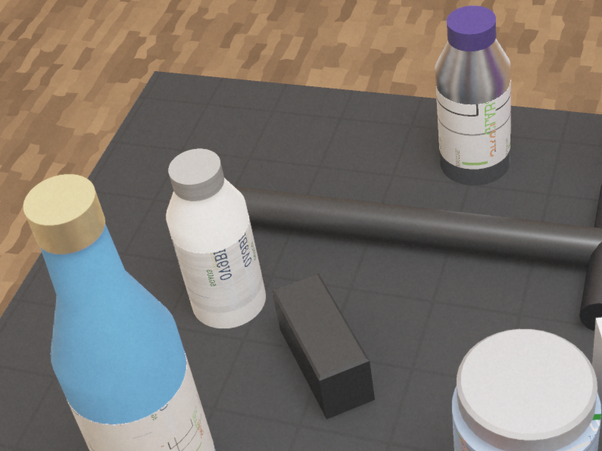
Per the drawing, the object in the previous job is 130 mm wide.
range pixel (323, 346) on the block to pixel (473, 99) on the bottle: 192 mm
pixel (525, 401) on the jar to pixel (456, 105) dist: 275 mm
